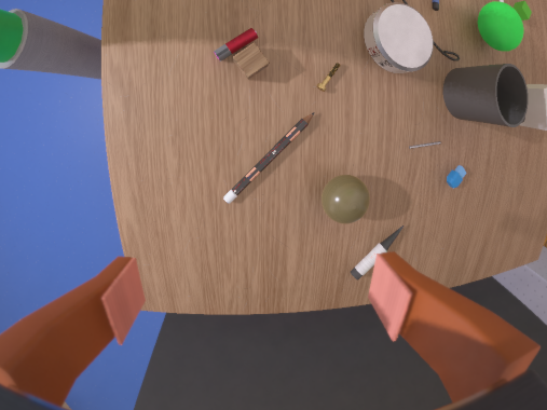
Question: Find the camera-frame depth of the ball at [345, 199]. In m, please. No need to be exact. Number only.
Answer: 0.29

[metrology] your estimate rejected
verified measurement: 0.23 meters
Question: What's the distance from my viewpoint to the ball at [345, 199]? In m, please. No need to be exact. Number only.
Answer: 0.23

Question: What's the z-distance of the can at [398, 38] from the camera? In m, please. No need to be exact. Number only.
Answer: 0.2

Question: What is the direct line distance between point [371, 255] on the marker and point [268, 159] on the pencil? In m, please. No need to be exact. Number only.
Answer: 0.16

